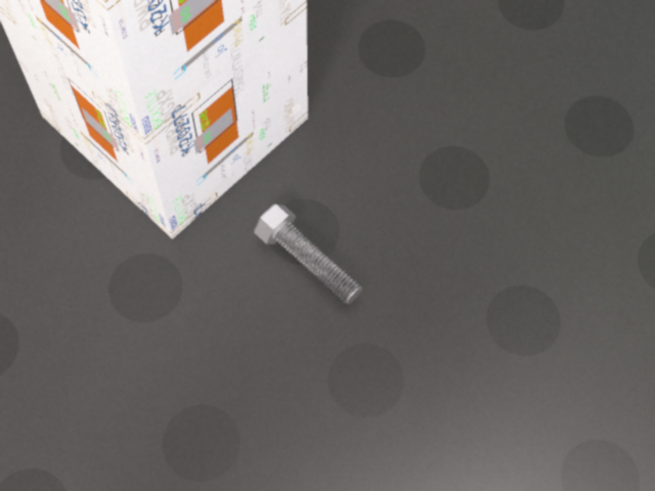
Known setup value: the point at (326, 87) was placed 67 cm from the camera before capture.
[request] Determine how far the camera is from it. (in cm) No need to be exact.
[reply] 67 cm.
